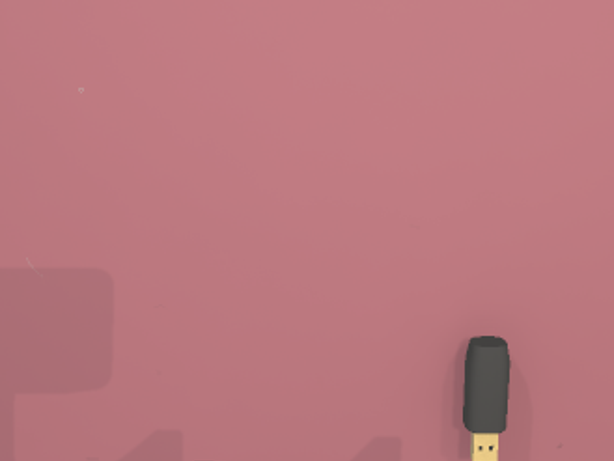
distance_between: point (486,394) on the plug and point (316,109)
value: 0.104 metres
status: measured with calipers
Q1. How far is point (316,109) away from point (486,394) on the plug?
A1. 0.104 metres.

